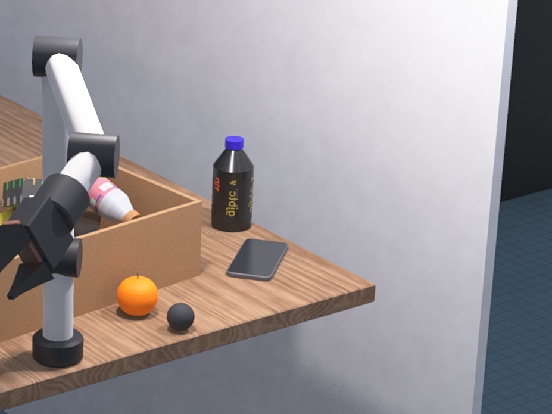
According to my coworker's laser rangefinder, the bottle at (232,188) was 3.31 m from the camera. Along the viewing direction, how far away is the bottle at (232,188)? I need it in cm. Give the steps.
Distance from the camera ≈ 331.0 cm (given)
So the depth is 331.0 cm.
